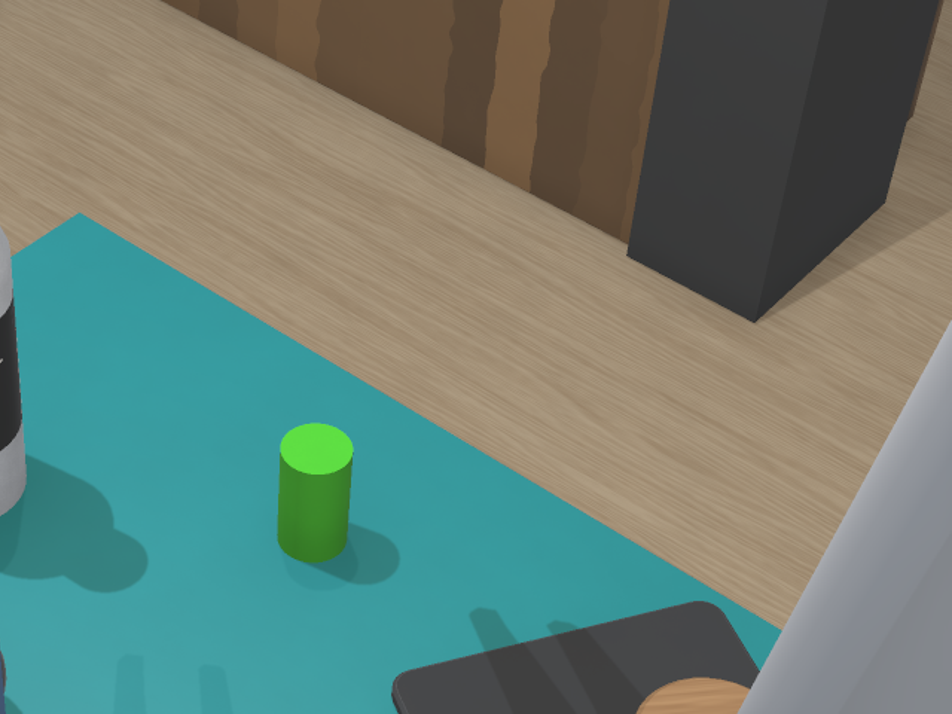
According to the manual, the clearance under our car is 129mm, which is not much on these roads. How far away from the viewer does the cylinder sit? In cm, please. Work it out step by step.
Real span ≈ 6.4 cm
Endpoints: (311, 561), (317, 425)
Apparent span = √((317 - 311)² + (561 - 425)²) = 136 px
Focal length ≈ 2220 px
Depth = focal length · real span / apparent span = 2220 · 6.4 / 136 = 104.5 cm
